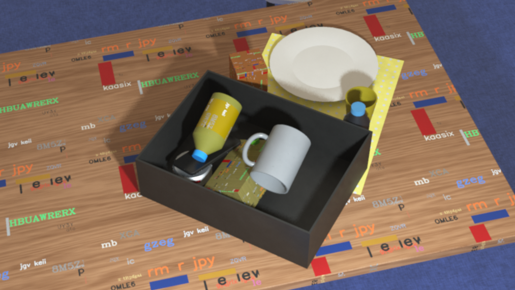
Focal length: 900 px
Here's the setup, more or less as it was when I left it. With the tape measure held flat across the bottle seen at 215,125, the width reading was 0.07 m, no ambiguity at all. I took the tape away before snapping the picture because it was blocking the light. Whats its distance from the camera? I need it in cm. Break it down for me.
Actual span = 7.0 cm (as stated)
Edge pixels: (199, 121), (227, 135)
Span in the image = √((227 - 199)² + (135 - 121)²) = 31 px
Depth = focal length · actual span / span in the image = 900 · 7.0 / 31 = 203.2 cm
